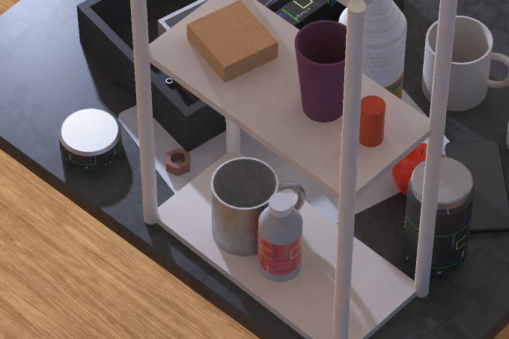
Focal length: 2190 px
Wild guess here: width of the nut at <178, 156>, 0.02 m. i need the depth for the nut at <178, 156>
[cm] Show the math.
Physical size ≈ 3.1 cm
Endpoints: (166, 162), (189, 162)
Apparent size = 189 − 166 = 23 px
Distance = focal length × physical size ÷ apparent size = 2190 × 3.1 ÷ 23 = 295.2 cm
